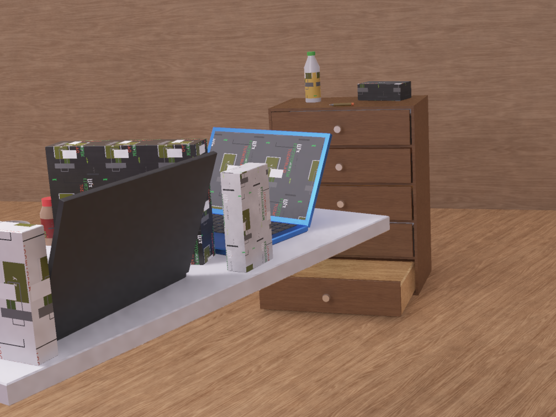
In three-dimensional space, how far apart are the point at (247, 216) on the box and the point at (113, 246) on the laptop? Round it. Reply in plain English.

Somewhere around 29 cm.

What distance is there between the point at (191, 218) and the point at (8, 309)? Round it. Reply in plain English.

I'd say 36 cm.

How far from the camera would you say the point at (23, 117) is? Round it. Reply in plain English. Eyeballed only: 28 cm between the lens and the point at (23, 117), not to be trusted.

Its depth is about 519 cm.

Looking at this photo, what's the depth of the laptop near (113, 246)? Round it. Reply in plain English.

129 cm from the camera.

